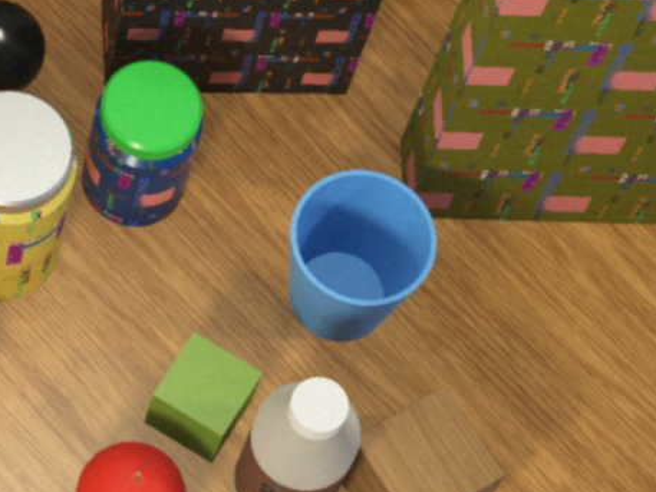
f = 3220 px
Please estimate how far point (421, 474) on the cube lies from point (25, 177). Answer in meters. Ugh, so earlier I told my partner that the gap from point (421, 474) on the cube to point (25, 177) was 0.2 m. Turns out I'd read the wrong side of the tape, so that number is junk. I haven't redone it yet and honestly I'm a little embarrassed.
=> 0.27
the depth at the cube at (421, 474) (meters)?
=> 1.75
